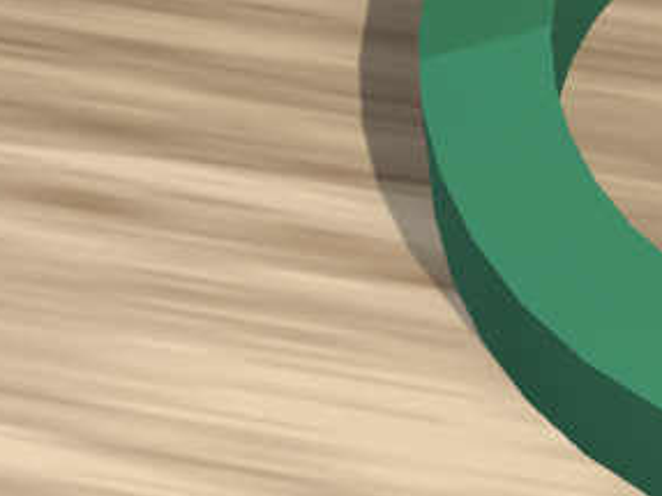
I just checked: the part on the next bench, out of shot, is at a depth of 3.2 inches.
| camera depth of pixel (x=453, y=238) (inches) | 9.8 |
